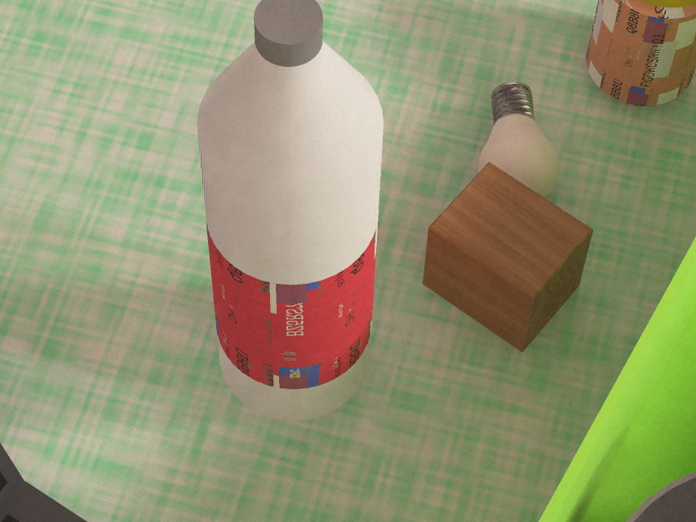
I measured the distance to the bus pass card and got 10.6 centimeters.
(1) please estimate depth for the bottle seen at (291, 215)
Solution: 82.8 centimeters
